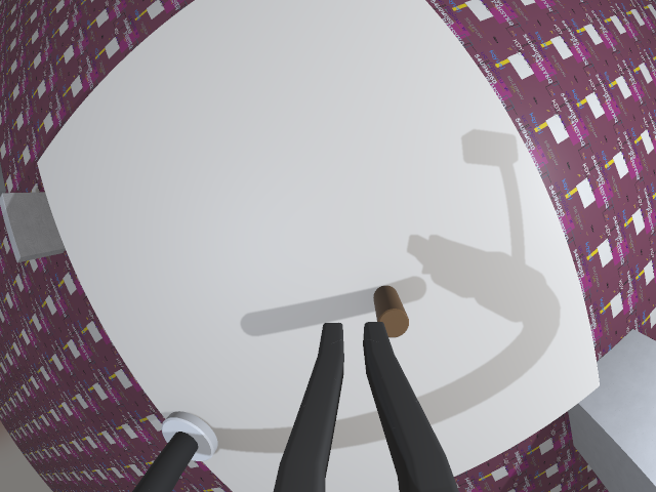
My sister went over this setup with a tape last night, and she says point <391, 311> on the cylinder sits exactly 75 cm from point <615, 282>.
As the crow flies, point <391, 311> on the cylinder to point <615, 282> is 75 cm.
